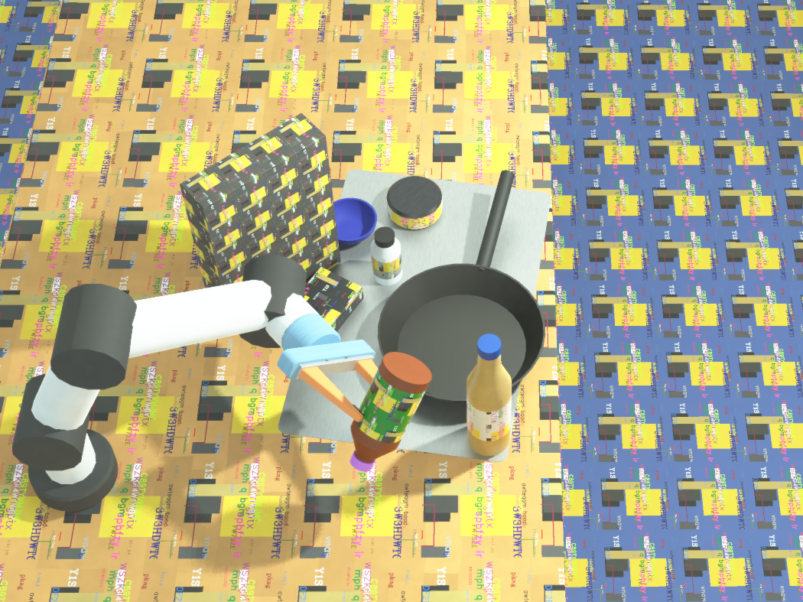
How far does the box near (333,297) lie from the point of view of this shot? It's 226 cm away.
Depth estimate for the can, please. It's roughly 236 cm from the lens.
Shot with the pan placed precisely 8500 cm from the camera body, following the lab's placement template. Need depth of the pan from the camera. 8500 cm can't be right. It looks like about 228 cm.
